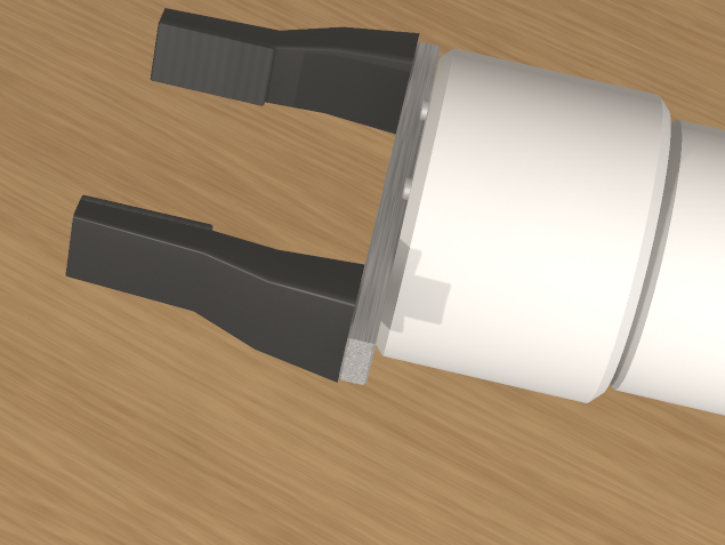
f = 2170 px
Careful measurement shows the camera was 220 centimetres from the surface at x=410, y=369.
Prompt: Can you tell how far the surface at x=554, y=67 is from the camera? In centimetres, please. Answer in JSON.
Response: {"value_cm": 244.1}

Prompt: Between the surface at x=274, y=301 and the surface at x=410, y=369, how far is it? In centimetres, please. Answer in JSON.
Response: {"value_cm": 165.2}

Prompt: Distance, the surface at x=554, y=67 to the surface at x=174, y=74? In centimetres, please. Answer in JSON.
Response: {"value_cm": 181.9}

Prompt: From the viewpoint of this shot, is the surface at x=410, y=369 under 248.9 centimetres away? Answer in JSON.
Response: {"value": true}

